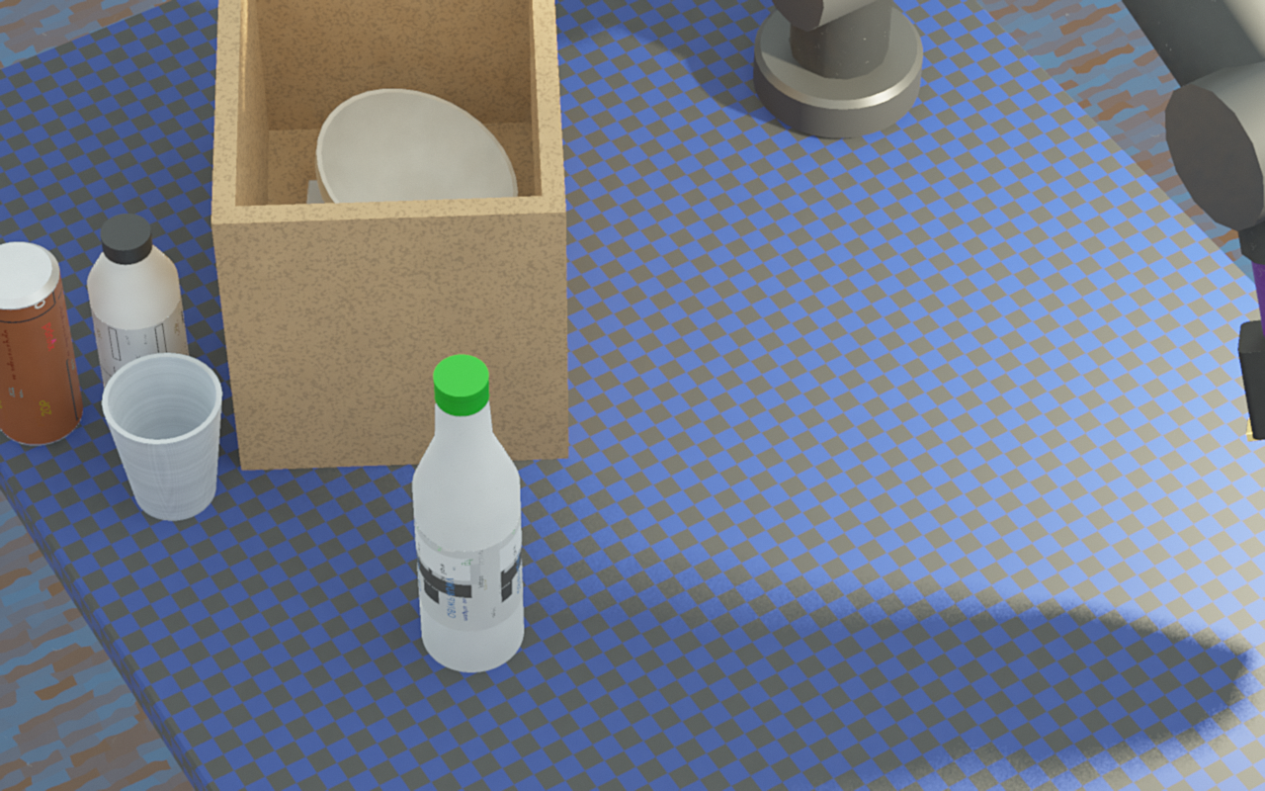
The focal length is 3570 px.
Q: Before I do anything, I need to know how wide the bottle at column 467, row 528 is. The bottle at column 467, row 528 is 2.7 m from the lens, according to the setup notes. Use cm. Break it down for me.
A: Depth ≈ 270.0 cm (your figure)
Edge pixels: (414, 515), (520, 511)
Size in pixels = √((520 - 414)² + (515 - 511)²) = 106 px
True size = depth · size in pixels / focal length = 270.0 · 106 / 3570 = 8.0 cm
